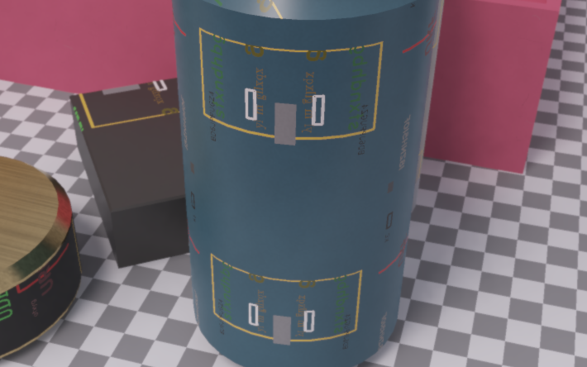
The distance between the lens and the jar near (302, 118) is 21.8 centimetres.
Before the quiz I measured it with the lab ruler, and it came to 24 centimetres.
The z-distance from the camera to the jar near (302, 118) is 24 centimetres.
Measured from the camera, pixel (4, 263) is 29.9 centimetres away.
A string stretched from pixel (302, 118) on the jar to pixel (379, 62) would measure 2.6 centimetres.
